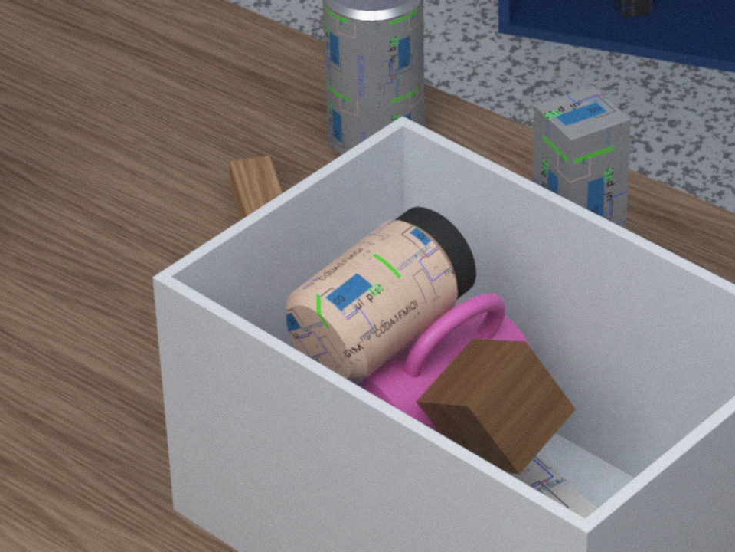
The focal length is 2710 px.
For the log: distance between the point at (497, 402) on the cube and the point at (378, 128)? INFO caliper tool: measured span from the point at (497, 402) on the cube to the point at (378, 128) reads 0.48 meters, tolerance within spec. 0.48 meters
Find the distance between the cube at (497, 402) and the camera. About 1.69 meters
